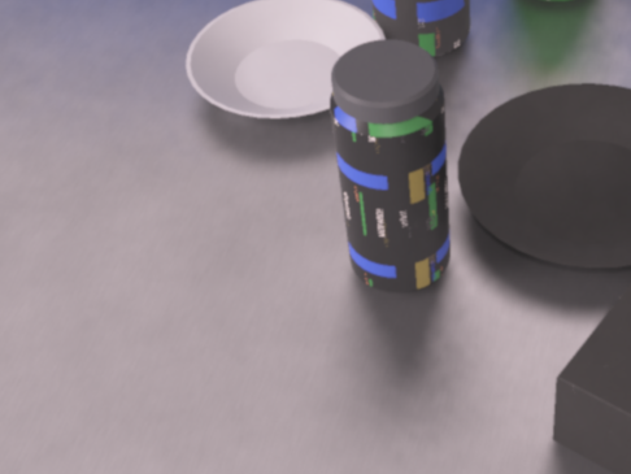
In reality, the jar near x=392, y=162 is 6 centimetres wide.
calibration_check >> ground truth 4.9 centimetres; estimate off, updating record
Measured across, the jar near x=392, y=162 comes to 4.9 centimetres.
